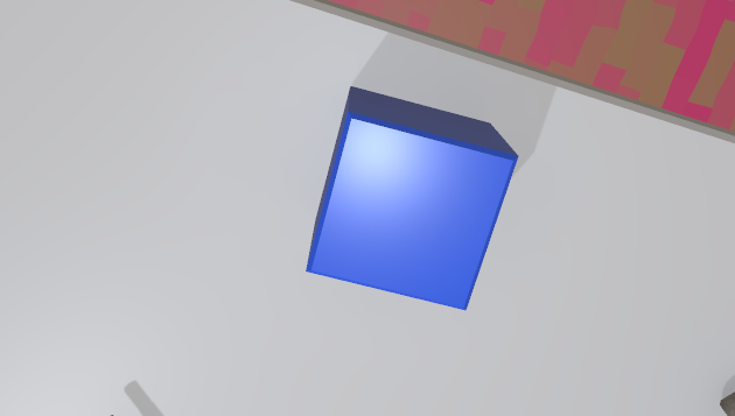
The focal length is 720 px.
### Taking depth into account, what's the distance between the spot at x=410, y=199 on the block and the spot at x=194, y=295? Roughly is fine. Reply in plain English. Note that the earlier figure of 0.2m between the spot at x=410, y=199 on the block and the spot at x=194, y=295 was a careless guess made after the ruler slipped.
They're about 0.09m apart.

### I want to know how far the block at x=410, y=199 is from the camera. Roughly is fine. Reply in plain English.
The block at x=410, y=199 sits about 0.18m away.

